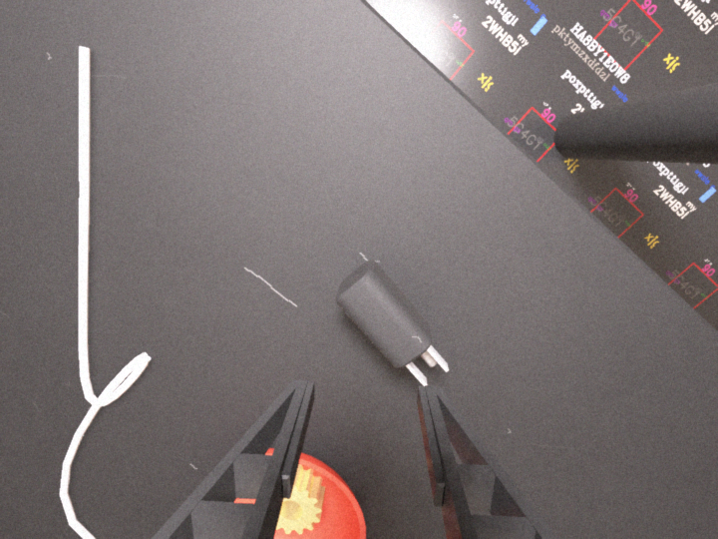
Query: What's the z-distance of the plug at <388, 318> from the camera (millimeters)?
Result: 177 millimetres.
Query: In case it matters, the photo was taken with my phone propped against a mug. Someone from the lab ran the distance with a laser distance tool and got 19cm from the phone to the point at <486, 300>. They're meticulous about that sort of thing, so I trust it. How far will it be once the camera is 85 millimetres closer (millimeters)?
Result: 105 millimetres.
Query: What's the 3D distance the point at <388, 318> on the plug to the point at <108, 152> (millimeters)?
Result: 147 millimetres.
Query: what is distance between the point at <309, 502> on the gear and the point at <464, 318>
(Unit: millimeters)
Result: 122 millimetres.
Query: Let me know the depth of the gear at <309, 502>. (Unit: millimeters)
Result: 207 millimetres.
